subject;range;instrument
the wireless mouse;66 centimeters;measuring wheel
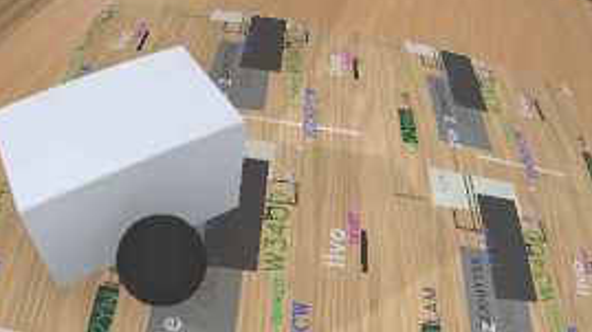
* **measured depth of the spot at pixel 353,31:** 40.8 centimeters
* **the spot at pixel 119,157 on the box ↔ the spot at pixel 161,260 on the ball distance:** 4.7 centimeters
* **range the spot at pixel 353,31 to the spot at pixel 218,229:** 23.2 centimeters
